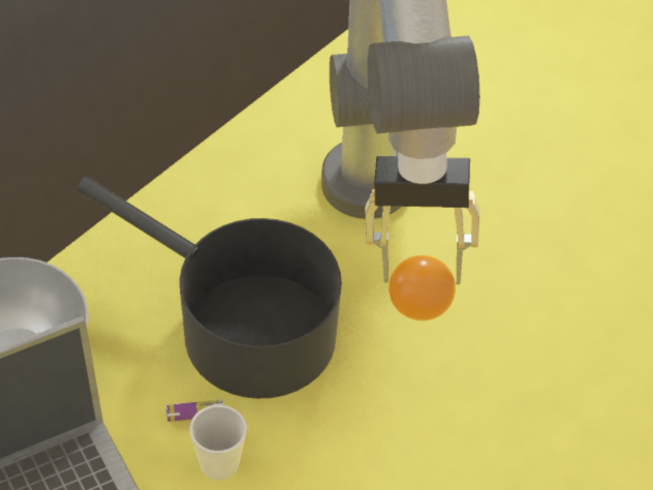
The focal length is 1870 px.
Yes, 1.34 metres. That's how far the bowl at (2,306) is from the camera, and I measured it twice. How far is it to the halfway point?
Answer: 0.67 metres
